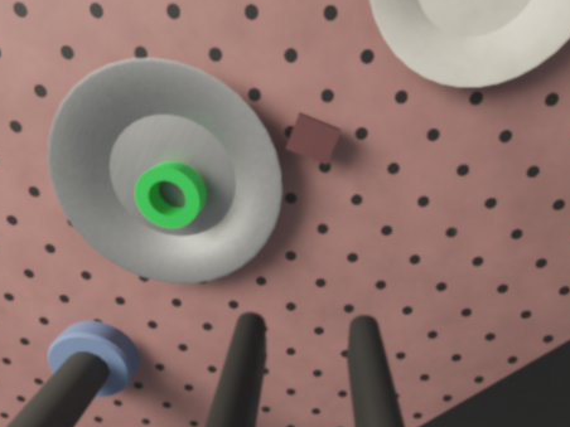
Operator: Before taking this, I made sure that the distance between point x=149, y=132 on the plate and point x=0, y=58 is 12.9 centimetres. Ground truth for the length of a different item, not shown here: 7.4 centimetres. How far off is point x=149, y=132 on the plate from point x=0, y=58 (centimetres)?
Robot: 12.9 centimetres
